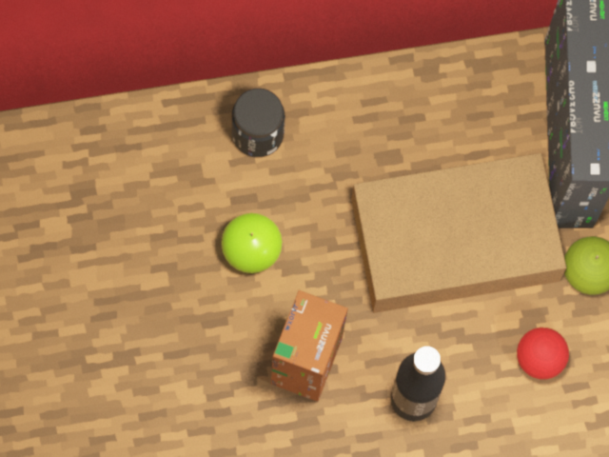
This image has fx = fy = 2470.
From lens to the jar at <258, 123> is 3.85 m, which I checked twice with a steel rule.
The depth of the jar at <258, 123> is 3.85 m.
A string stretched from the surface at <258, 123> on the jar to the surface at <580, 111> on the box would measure 0.51 m.
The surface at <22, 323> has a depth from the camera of 3.87 m.
